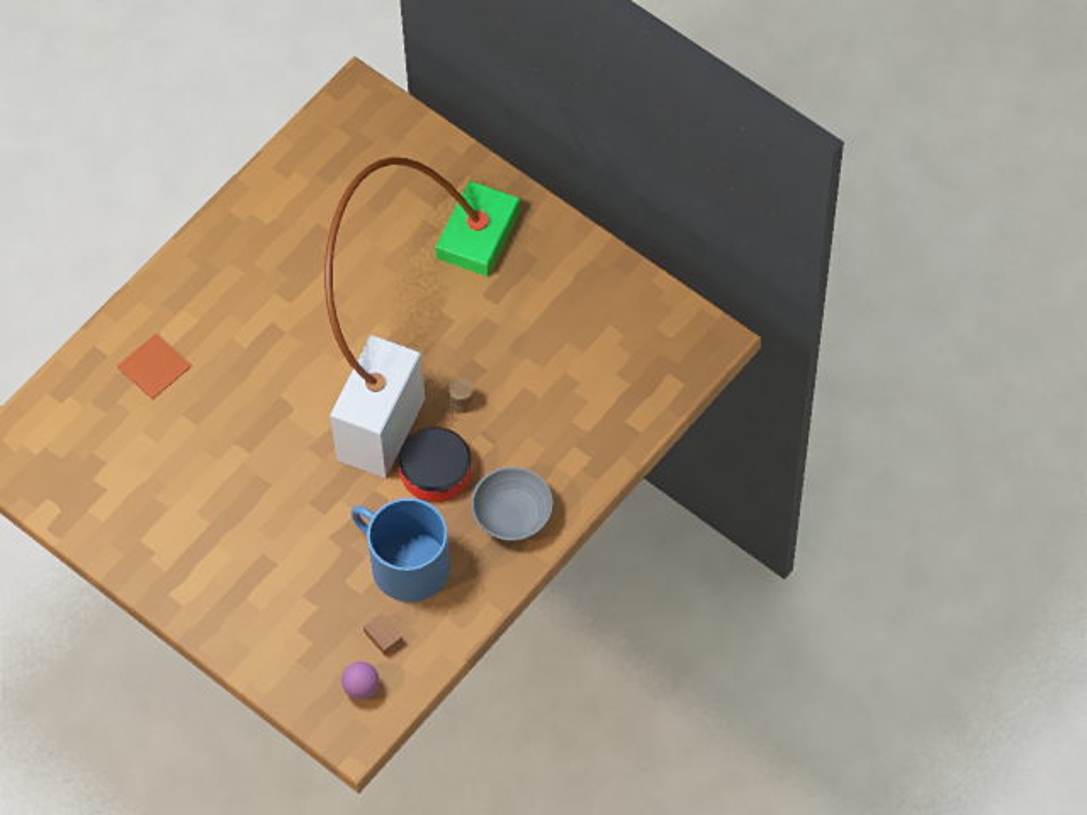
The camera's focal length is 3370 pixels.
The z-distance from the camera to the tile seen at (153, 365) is 13.3 ft.
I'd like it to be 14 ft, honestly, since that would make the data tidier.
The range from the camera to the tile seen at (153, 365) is 13.3 ft.
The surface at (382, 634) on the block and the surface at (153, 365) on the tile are 1.5 ft apart.
